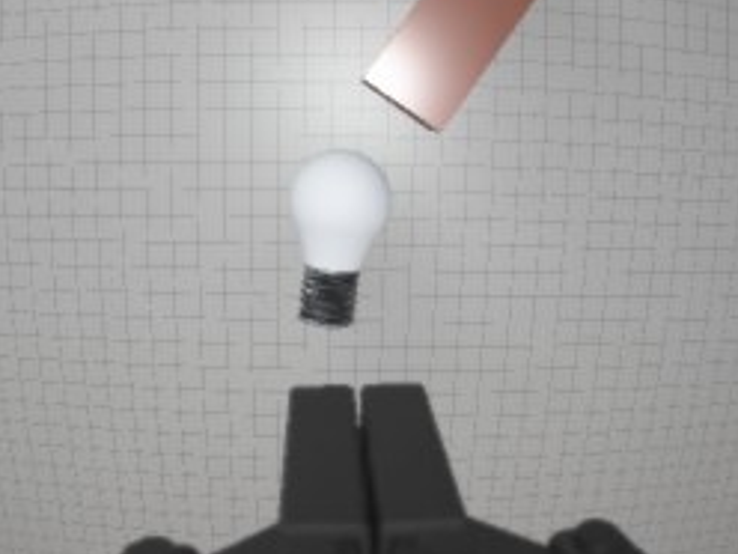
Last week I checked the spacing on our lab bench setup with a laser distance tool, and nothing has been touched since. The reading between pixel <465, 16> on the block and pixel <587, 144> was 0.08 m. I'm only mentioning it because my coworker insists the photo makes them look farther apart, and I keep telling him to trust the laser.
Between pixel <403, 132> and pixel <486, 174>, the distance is 0.04 m.
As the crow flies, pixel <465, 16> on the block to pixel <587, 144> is 0.08 m.
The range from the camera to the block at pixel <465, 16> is 0.23 m.
